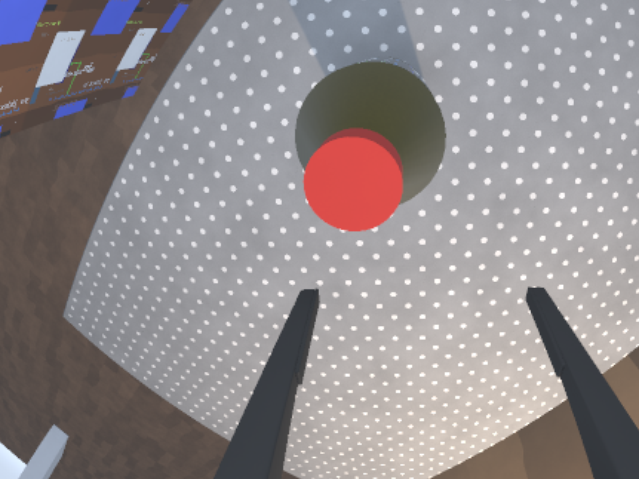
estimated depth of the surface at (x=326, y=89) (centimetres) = 16
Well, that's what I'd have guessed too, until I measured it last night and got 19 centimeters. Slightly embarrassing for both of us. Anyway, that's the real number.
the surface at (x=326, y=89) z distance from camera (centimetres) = 19
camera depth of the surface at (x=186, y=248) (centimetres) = 48
